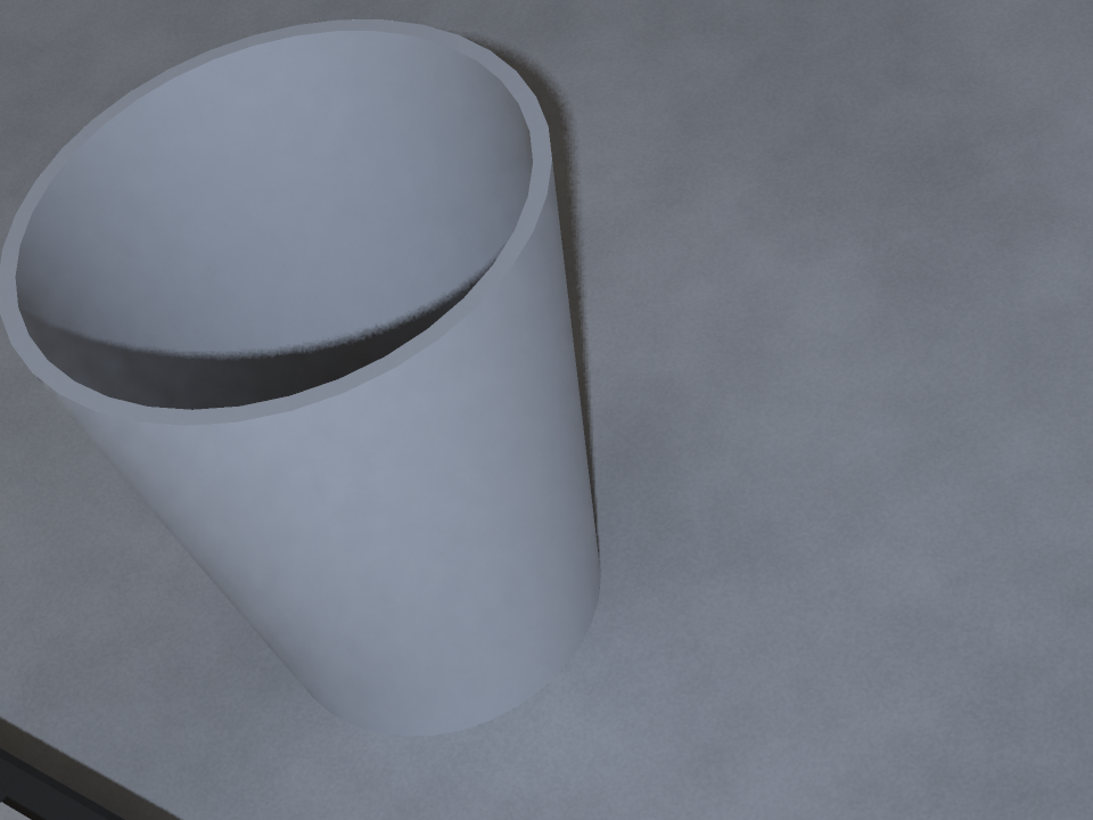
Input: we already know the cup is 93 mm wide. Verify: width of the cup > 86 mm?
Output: yes
